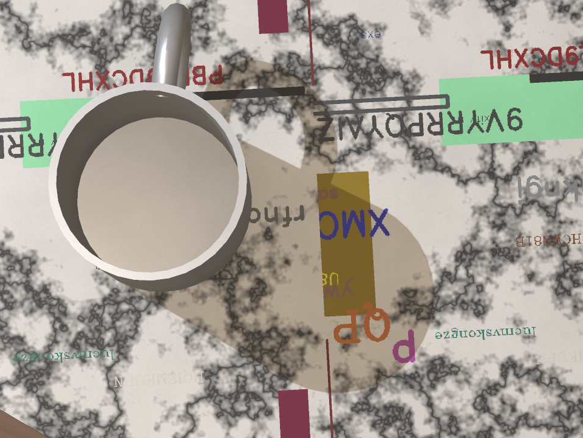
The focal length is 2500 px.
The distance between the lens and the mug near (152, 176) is 1.024 m.
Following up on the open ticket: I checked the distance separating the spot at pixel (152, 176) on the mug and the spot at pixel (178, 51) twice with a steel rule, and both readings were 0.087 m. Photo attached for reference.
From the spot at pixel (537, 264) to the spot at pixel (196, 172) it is 0.145 m.
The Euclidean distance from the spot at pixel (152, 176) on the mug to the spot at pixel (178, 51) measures 0.087 m.
